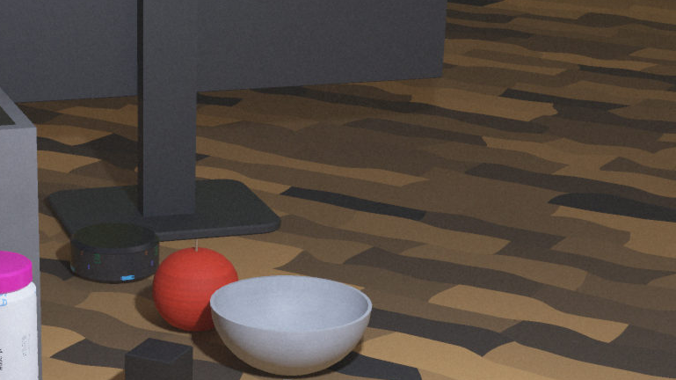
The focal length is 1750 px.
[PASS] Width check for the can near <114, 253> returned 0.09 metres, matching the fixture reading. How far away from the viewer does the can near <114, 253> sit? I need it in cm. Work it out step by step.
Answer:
Real size: about 9.0 cm (your figure)
Opposite edges: (70, 253), (158, 253)
Size in the image = 158 - 70 = 88 px
Distance = focal length * real size / size in the image = 1750 * 9.0 / 88 = 179.0 cm
